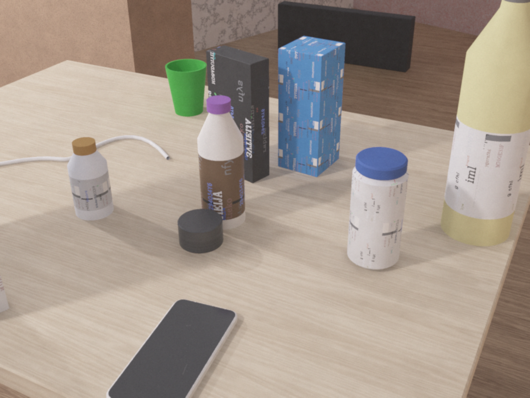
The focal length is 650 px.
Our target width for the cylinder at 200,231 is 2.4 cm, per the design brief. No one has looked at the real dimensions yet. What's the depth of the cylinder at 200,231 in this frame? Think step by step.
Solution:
Actual size ~ 5.5 cm
Edges: (178, 232), (222, 229)
Size in pixels = sqrt((222 - 178)**2 + (232 - 229)**2) = 44 px
Depth = focal length * actual size / size in pixels = 650 * 5.5 / 44 = 81.2 cm
